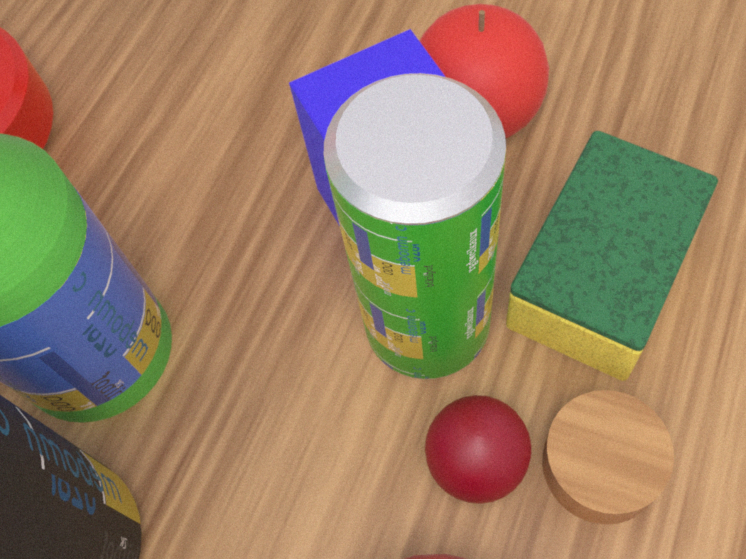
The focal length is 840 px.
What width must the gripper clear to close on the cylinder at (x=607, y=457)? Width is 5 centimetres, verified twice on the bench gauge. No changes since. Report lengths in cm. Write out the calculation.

True size = 5.0 cm (your figure)
There's nothing to calculate: the width is 5.0 cm.
